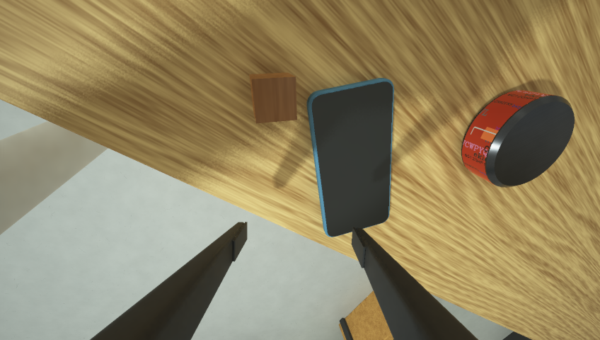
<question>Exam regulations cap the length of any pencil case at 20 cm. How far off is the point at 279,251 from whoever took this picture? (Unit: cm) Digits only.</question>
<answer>121.3</answer>
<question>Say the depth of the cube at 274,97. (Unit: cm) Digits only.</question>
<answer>15</answer>
